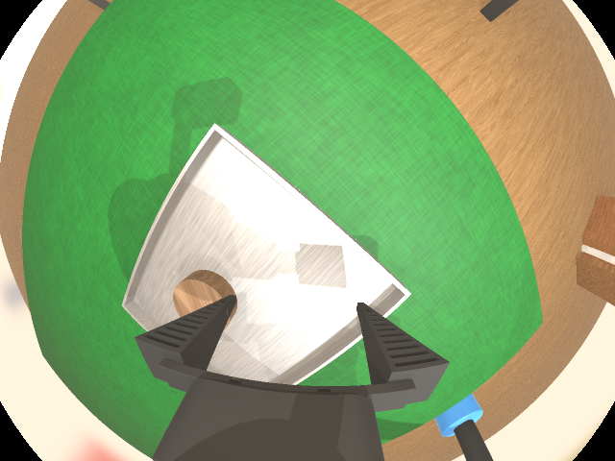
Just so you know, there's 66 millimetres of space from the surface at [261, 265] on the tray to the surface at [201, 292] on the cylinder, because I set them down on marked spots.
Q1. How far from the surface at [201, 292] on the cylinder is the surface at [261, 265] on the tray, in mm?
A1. 66 millimetres.

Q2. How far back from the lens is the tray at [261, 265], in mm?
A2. 206 millimetres.

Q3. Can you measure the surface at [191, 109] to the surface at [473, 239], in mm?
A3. 332 millimetres.

